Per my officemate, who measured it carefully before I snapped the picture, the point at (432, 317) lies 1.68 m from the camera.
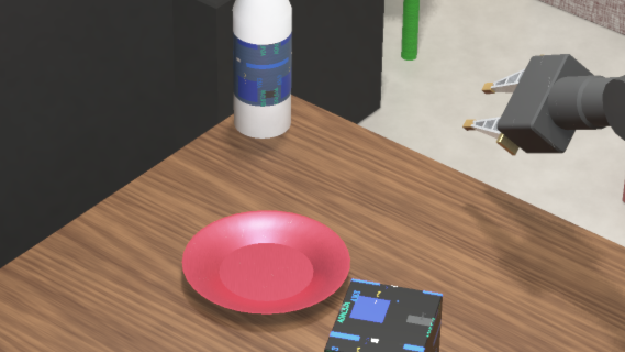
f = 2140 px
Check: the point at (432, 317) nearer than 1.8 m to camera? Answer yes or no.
yes

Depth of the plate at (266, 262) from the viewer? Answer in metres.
1.85 m

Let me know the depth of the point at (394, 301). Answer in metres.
1.7 m

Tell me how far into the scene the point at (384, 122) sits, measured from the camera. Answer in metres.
3.19 m

